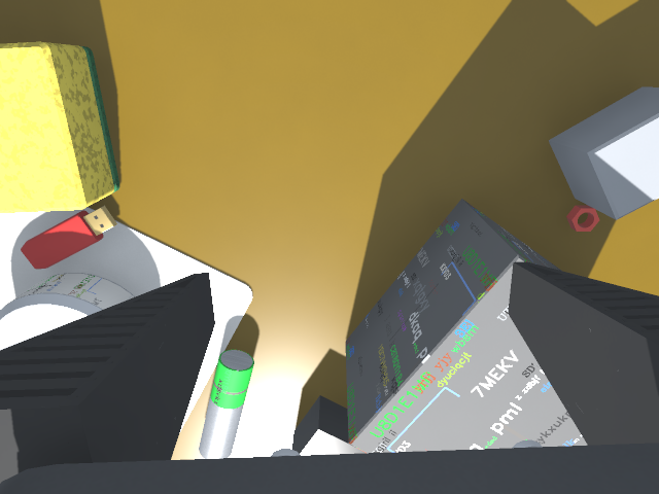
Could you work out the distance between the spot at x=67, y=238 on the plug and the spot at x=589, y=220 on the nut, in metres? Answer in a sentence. My estimate is 0.282 m.
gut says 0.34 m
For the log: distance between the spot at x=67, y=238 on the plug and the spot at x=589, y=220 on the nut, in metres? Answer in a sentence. That's roughly 0.282 m.
